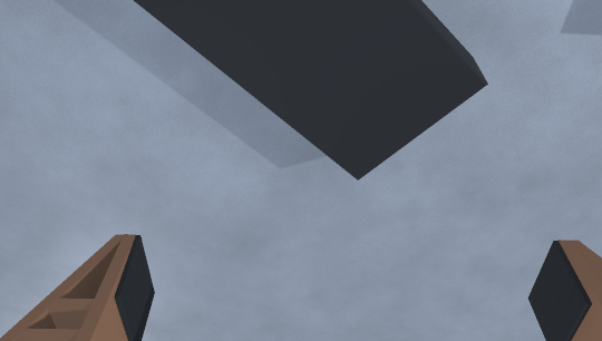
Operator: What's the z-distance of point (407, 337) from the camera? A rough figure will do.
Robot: approximately 36 centimetres
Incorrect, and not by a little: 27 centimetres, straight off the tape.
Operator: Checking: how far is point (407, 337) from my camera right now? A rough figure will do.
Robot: 27 centimetres
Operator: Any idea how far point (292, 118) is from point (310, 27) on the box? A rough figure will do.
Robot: approximately 3 centimetres
